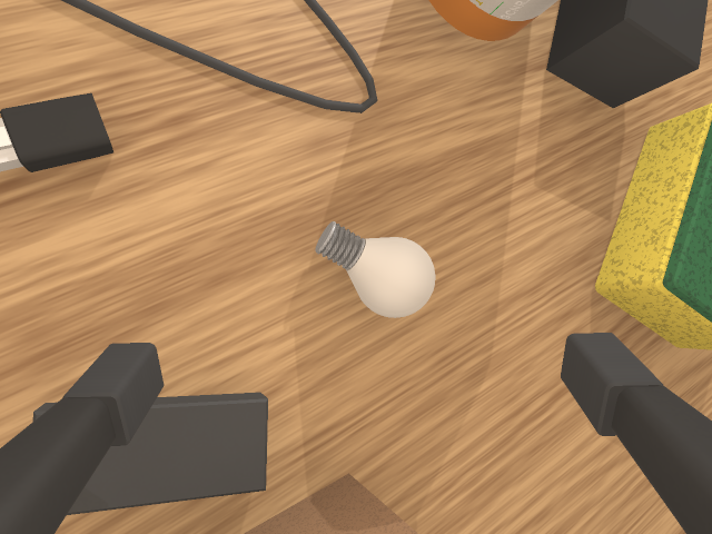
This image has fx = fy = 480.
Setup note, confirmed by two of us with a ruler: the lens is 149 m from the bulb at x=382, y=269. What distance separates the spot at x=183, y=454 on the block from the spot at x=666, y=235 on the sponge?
190 mm
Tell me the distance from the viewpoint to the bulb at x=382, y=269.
I think there's been a mix-up: it looks like 149 mm, not 149 m.
